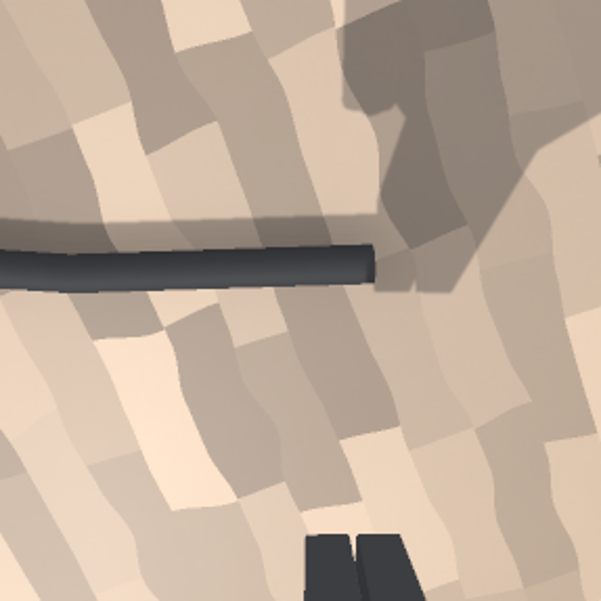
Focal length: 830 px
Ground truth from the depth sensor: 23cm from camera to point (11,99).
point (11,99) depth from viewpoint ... 23cm.
